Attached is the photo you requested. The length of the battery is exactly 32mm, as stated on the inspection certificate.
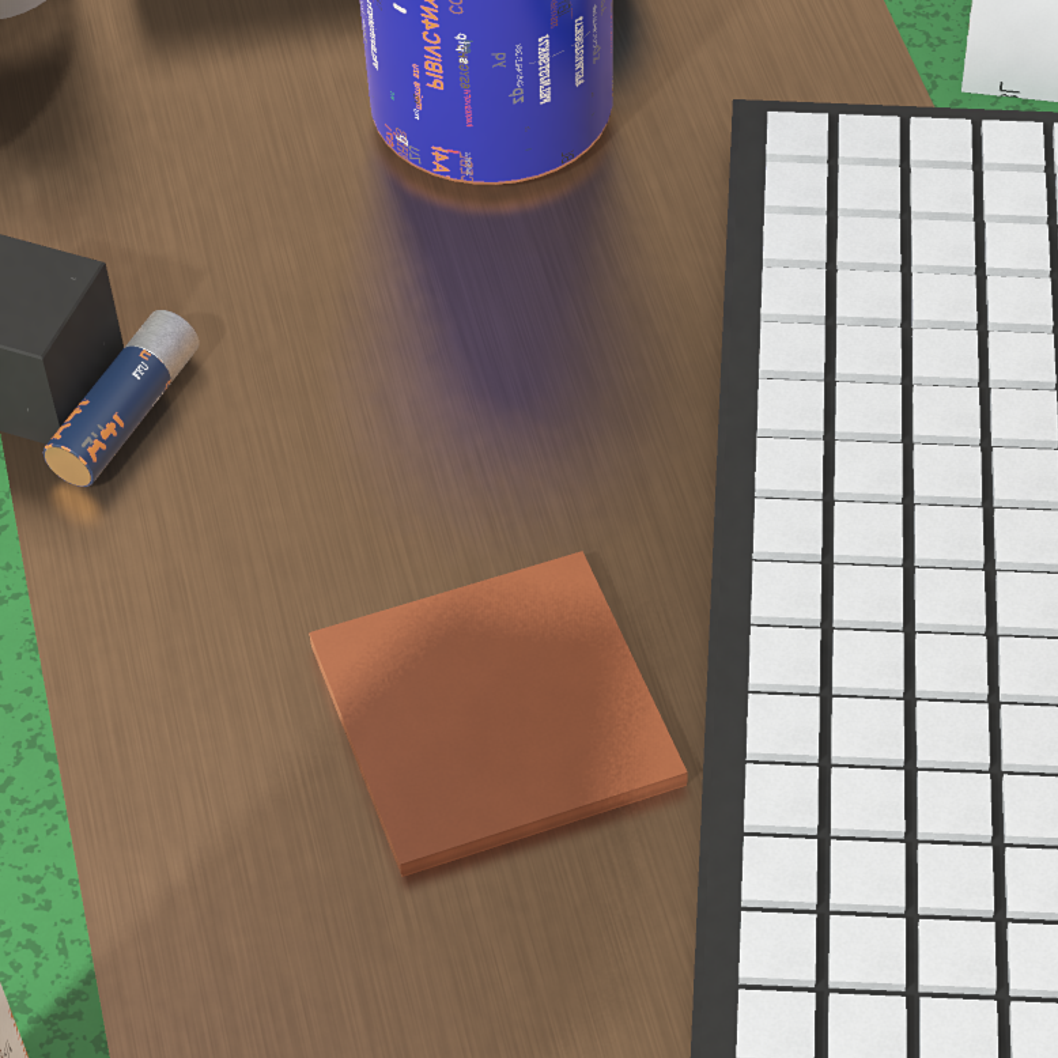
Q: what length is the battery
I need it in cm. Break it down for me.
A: Actual size ≈ 3.2 cm, as given
No estimate is needed, so the answer is 3.2 cm.
